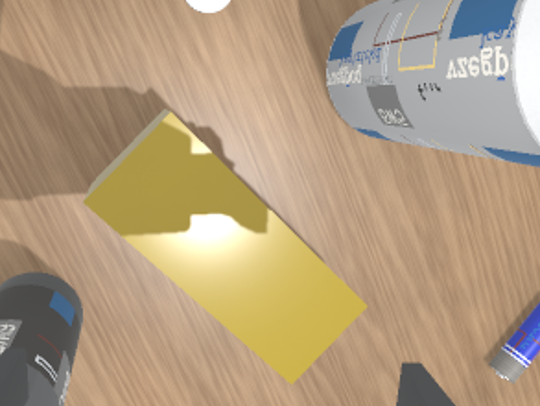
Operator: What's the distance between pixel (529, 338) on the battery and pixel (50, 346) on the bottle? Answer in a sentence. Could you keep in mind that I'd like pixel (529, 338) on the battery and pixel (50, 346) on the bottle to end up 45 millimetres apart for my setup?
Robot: The 3D distance between pixel (529, 338) on the battery and pixel (50, 346) on the bottle comes to 249 millimetres.
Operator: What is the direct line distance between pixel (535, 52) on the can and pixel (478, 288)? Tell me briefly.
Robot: Pixel (535, 52) on the can and pixel (478, 288) are 191 millimetres apart.
